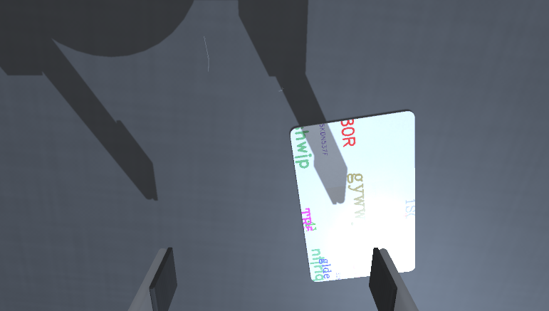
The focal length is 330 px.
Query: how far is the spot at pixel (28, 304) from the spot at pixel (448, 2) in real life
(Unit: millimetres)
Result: around 257 millimeters
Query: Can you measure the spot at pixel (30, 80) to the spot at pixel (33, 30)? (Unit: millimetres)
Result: around 21 millimeters
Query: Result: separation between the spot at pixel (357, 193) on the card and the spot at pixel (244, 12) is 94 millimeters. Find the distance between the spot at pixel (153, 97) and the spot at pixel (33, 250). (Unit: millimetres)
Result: around 109 millimeters
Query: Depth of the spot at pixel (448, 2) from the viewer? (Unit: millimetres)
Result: around 130 millimeters
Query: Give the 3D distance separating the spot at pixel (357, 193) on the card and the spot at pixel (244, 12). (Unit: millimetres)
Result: 94 millimeters
